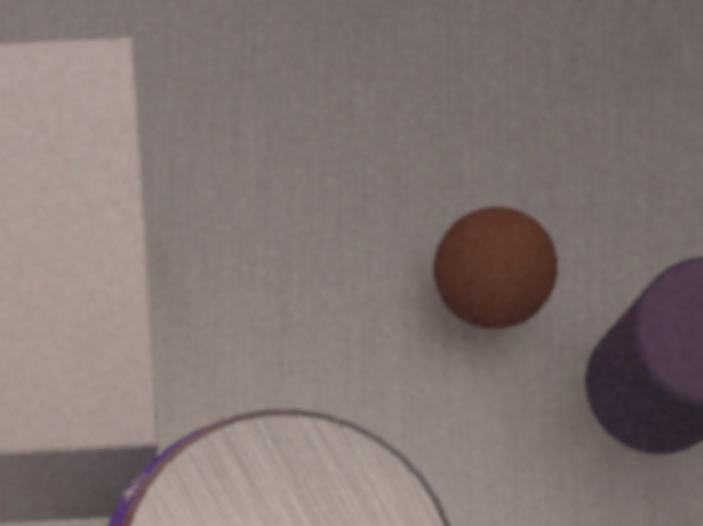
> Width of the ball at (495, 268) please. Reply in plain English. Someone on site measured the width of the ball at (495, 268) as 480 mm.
480 mm can't be right. It looks like about 31 mm.
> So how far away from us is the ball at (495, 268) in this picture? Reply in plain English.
Approximately 703 mm.
